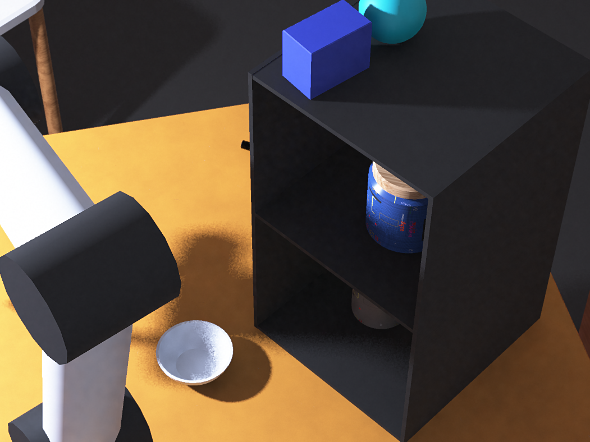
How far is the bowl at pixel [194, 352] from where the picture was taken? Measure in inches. 65.4
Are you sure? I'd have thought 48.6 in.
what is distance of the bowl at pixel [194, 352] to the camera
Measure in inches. 65.4
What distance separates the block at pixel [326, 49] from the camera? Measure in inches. 52.1
